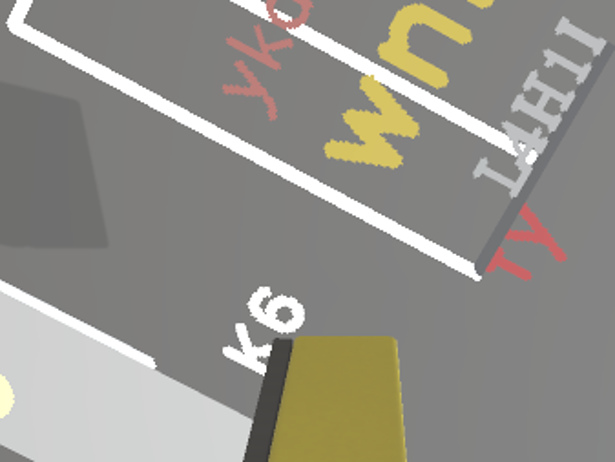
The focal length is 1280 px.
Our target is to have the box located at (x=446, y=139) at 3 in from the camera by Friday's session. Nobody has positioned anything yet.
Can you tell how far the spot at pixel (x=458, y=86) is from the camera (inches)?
It's about 6.1 in away.
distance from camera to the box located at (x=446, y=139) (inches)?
6.2 in.
